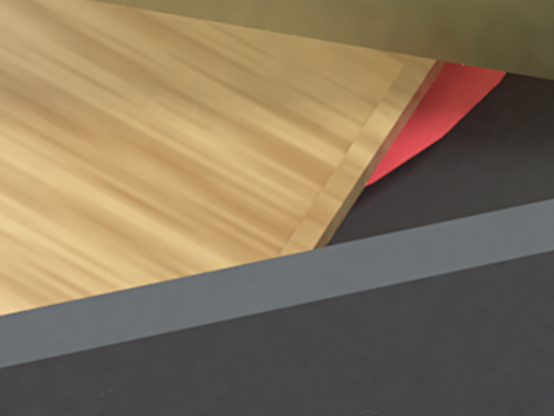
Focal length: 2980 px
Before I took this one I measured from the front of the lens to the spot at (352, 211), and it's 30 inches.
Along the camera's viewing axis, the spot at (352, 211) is 30 inches out.
